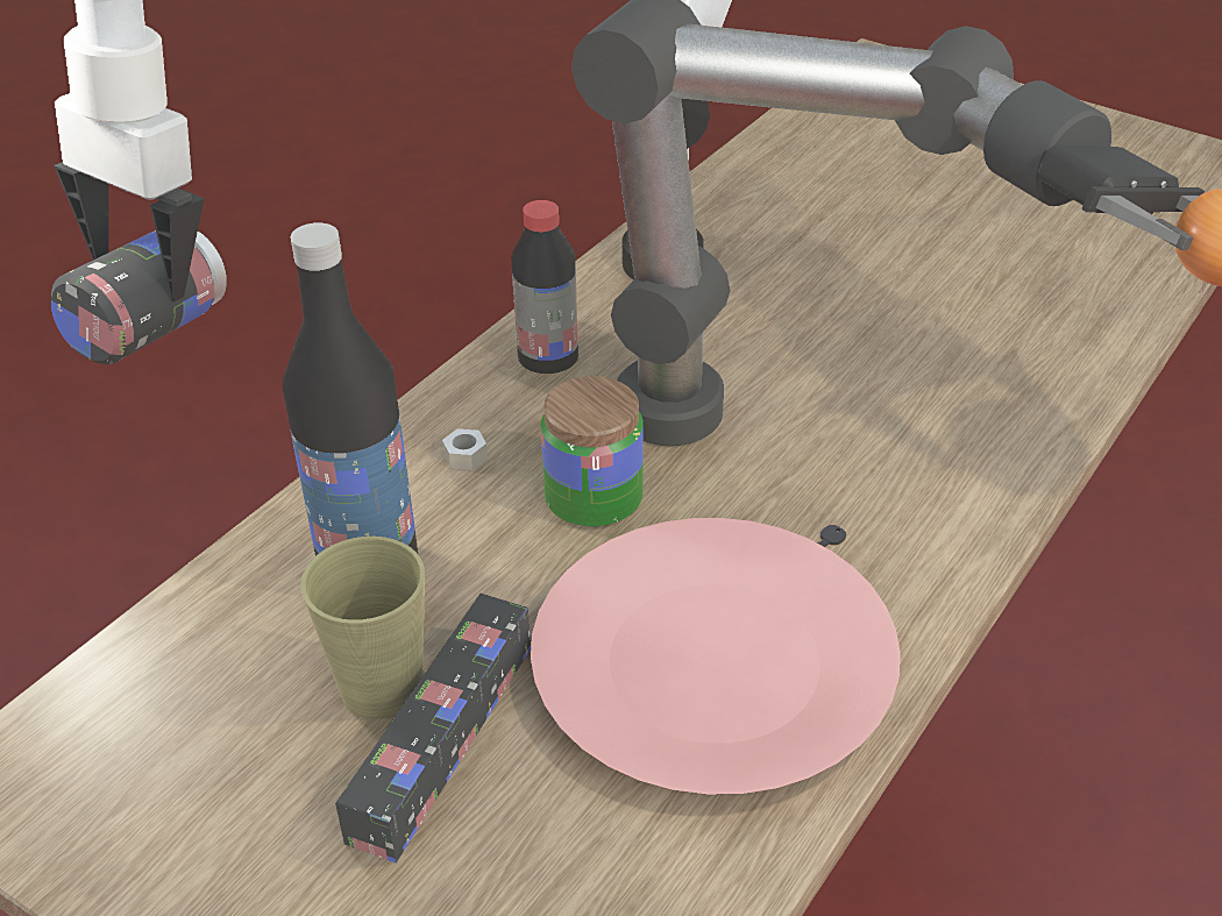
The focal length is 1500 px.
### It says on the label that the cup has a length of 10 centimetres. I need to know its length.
10 centimetres.

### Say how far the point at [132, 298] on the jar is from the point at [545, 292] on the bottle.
It comes to 26.9 centimetres.

